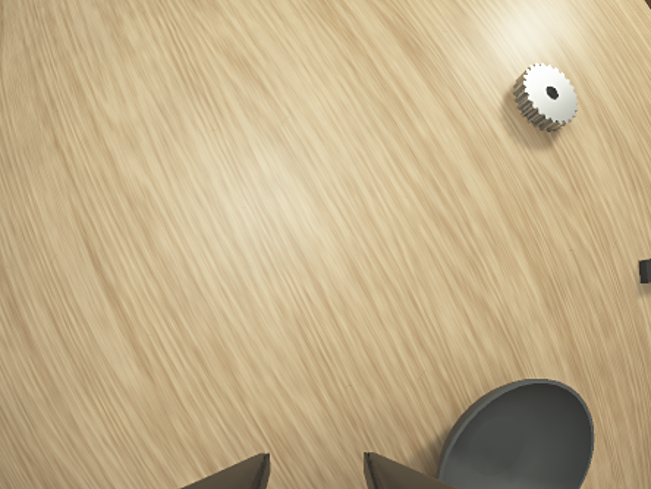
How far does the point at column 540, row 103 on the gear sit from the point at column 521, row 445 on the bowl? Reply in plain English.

approx 288 millimeters

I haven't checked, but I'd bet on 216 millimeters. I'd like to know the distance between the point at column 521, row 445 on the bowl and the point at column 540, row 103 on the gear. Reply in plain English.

It's about 288 millimeters.

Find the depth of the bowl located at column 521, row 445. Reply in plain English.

Roughly 286 millimeters from the viewpoint.

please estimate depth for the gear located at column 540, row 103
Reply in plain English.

Maybe 300 millimeters.

